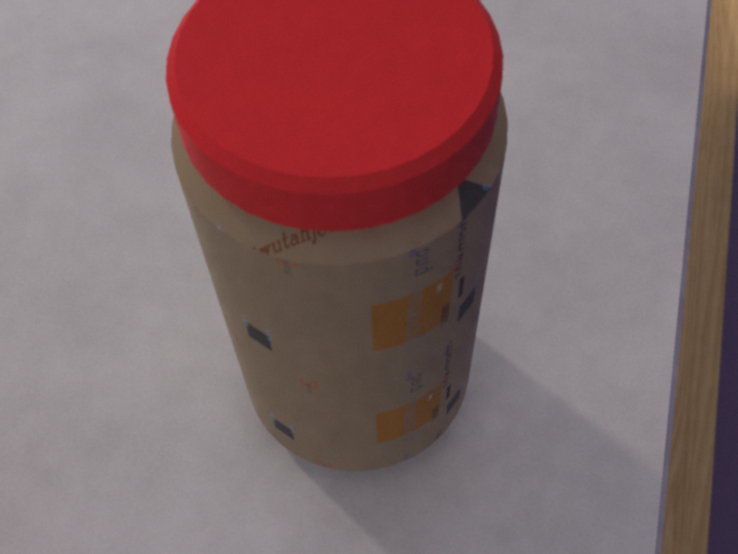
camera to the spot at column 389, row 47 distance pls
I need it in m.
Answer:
0.17 m.
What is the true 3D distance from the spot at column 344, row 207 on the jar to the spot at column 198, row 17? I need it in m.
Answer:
0.048 m.
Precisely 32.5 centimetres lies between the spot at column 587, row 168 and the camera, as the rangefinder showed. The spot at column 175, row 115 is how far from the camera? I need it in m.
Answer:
0.166 m.
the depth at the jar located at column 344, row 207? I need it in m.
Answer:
0.159 m.
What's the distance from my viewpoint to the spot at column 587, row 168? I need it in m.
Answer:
0.325 m.
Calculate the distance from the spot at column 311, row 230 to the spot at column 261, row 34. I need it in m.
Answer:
0.037 m.
